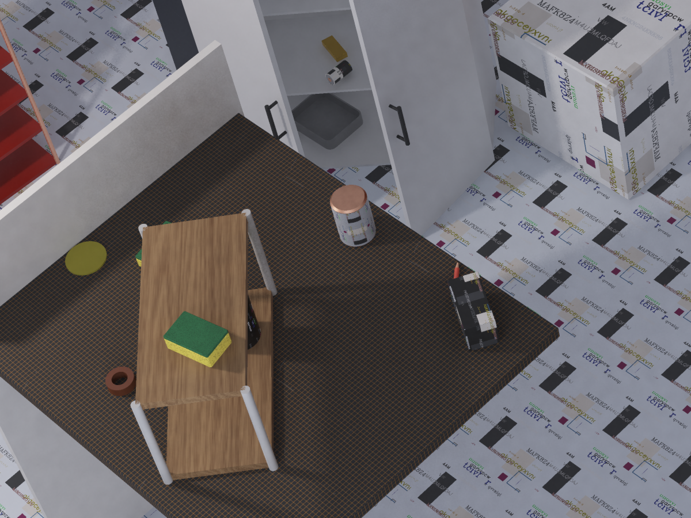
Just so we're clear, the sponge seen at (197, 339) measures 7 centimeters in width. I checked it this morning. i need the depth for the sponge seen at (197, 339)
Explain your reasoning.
Physical span ≈ 7.0 cm (from the question)
Edges: (189, 357), (206, 320)
Span in pixels = sqrt((206 - 189)^2 + (357 - 320)^2) = 41 px
Focal length ≈ 2330 px
Depth = focal length * physical span / span in pixels = 2330 * 7.0 / 41 = 397.8 cm
